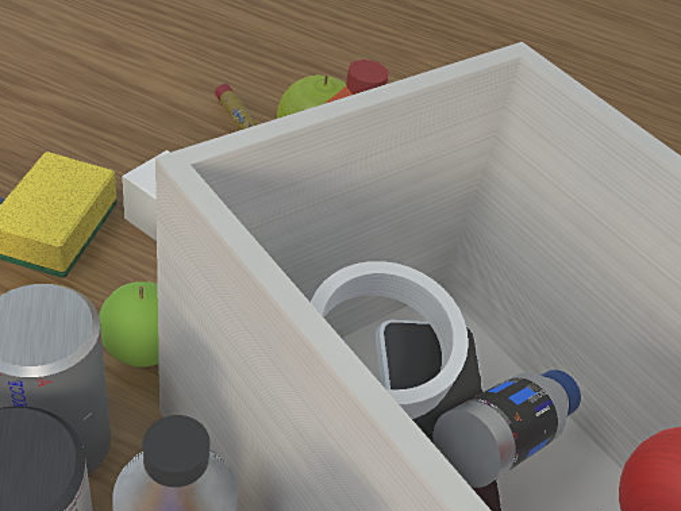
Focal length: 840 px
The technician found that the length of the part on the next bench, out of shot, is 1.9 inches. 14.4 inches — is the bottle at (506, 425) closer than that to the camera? no
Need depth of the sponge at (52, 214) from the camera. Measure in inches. 24.8
